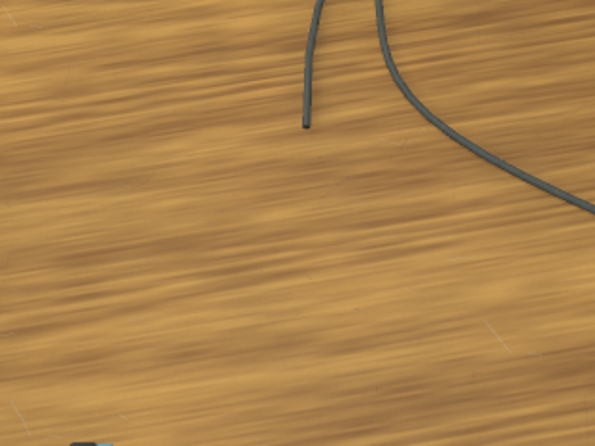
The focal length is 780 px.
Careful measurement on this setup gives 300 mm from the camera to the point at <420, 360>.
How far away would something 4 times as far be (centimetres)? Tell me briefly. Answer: That would be 120 centimeters.
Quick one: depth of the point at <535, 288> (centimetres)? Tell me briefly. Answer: That's 30.7 centimeters.
